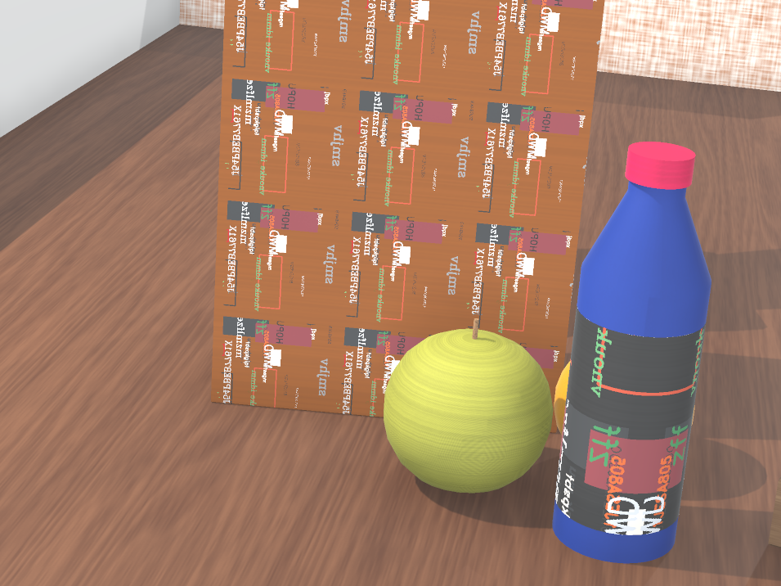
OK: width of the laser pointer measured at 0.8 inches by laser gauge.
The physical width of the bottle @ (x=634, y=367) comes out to 2.3 inches.
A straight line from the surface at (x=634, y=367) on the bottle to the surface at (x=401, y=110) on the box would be 7.5 inches long.
